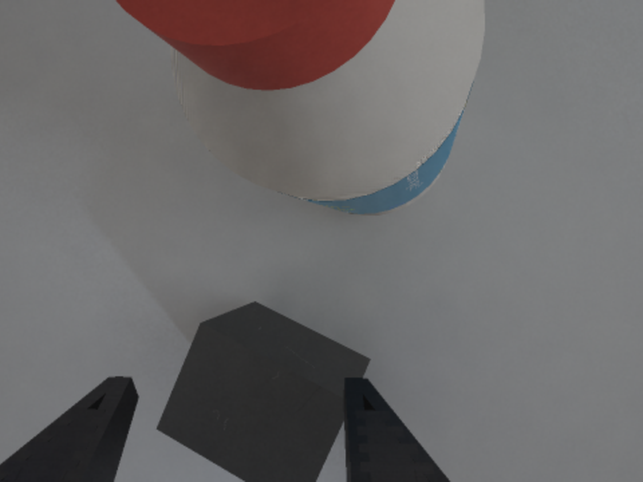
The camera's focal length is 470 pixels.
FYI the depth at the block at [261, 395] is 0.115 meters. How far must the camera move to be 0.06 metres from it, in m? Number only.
0.055
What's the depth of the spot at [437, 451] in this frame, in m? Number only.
0.145
